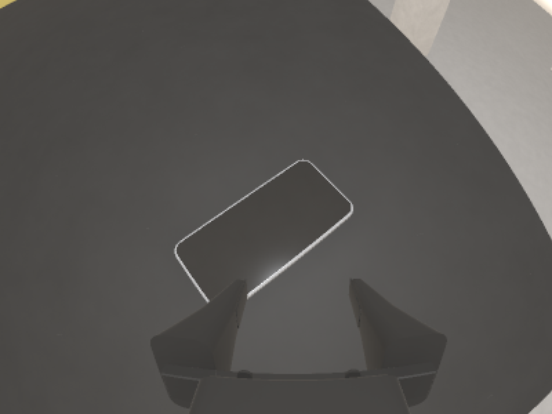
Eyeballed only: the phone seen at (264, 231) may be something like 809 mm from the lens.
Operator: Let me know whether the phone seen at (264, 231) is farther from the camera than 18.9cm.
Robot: yes
